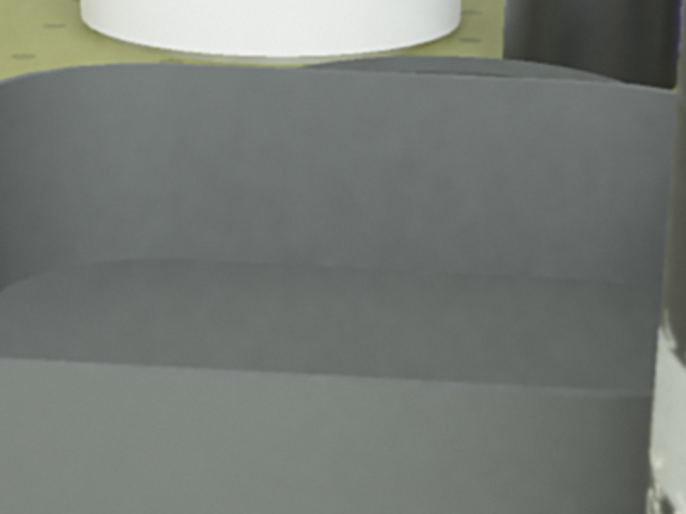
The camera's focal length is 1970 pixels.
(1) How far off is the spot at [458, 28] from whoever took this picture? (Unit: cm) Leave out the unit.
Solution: 75
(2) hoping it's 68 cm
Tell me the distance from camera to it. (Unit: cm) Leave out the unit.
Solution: 75
